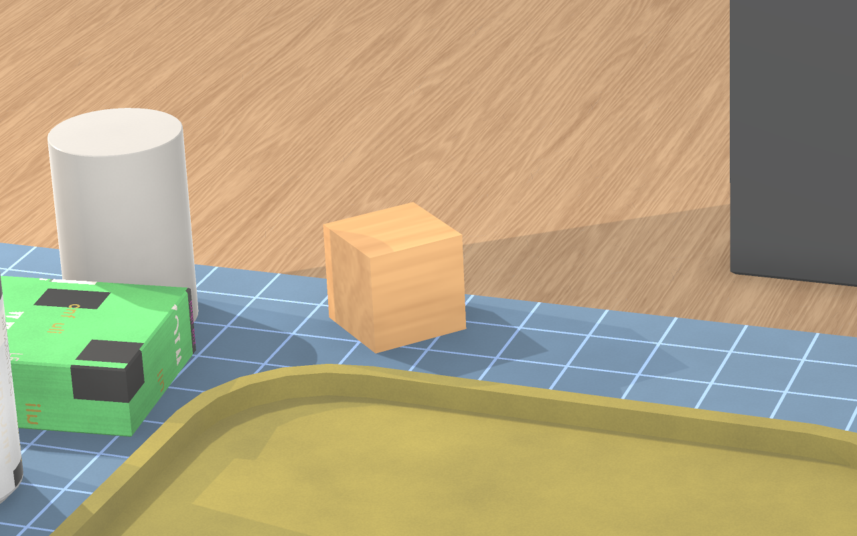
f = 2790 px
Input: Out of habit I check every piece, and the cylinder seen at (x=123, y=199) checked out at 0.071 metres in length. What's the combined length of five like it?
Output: 0.355 metres
